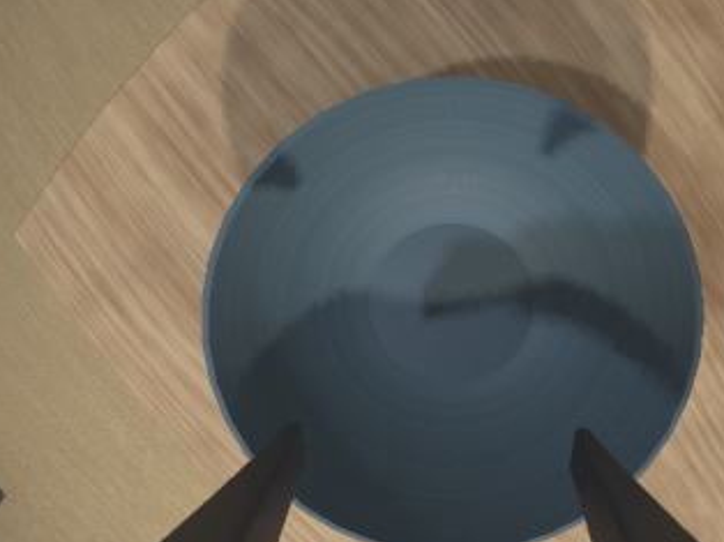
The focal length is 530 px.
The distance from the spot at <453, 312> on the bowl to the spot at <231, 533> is 16.1 cm.
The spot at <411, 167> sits 21.9 cm from the camera.
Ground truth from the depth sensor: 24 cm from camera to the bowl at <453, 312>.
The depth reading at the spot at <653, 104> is 21 cm.
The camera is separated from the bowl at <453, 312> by 24 cm.
